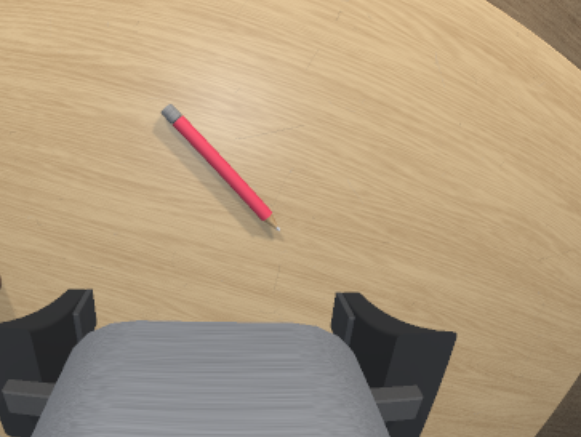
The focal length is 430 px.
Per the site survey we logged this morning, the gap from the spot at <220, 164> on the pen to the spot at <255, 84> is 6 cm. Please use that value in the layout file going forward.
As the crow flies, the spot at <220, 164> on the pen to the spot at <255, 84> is 6 cm.
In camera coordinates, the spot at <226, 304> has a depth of 32.5 cm.
